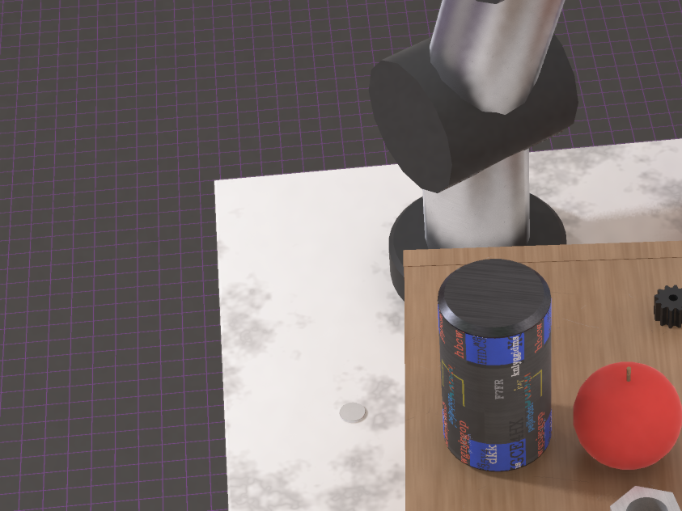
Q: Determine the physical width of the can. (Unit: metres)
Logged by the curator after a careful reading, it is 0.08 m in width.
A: No need to estimate: it's 0.08 m.
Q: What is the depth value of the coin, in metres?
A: The camera is 2.15 m from the coin.
